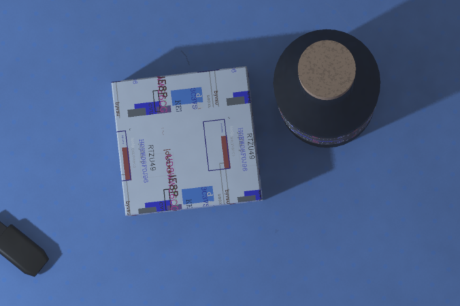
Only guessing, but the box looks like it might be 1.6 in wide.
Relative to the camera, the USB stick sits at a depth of 54.9 in.
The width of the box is 3.3 in.
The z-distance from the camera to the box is 54.4 in.
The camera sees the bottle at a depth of 46.5 in.
